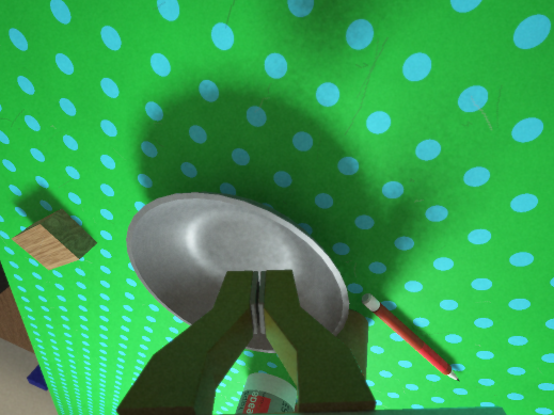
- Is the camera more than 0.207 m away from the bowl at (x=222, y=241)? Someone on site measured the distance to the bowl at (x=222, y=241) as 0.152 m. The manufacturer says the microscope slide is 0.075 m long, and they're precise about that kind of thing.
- no
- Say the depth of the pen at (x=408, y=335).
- 0.152 m from the camera.
